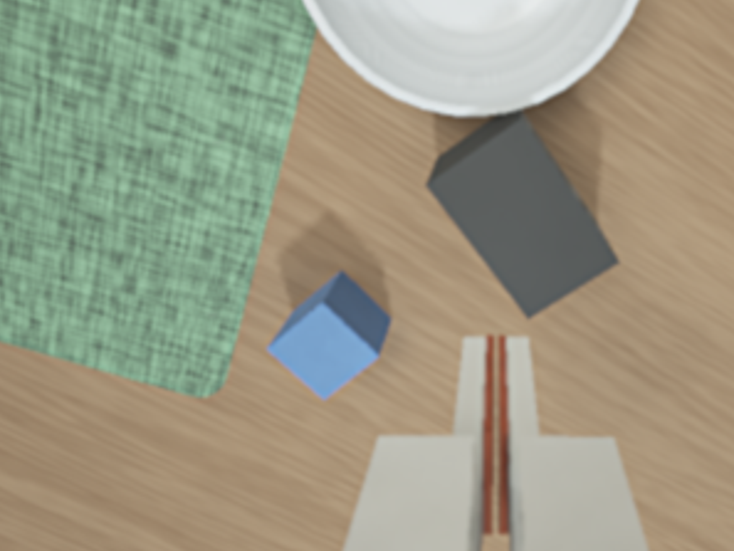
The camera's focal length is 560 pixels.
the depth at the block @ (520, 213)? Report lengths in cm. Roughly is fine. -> 18 cm from the camera.
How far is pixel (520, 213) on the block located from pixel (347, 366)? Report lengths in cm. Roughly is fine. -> Straight line: 10 cm.
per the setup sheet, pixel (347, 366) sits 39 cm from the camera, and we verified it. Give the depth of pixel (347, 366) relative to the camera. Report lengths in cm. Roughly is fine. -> It's 39 cm away.
